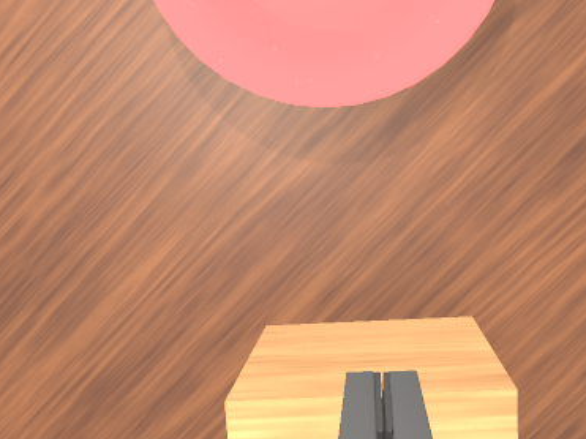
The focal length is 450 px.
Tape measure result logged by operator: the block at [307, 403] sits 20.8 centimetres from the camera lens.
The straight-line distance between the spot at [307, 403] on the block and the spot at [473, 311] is 12.7 centimetres.
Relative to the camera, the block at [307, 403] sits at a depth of 20.8 centimetres.
